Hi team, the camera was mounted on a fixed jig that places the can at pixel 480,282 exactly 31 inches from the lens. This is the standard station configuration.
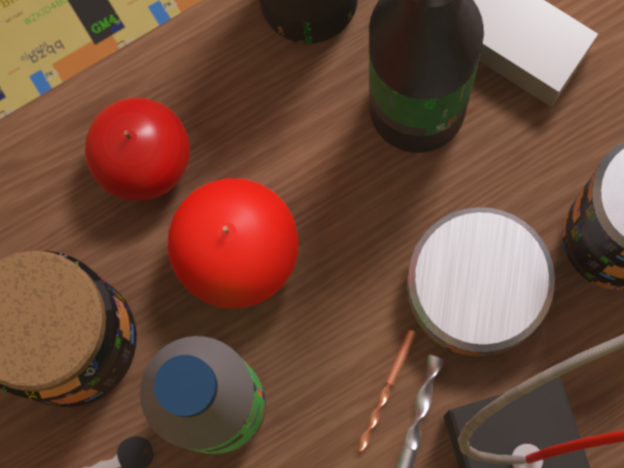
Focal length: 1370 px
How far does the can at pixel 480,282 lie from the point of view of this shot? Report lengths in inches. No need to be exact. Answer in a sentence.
The answer is 31 inches.
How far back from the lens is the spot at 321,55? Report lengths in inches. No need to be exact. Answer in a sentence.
It's 34 inches away.
